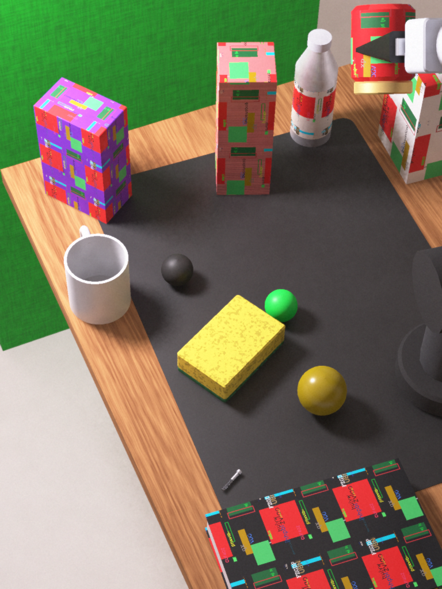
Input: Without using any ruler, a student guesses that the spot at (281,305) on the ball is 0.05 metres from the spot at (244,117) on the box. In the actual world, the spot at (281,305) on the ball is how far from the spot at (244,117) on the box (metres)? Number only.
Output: 0.24
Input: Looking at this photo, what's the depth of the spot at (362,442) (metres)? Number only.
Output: 1.48
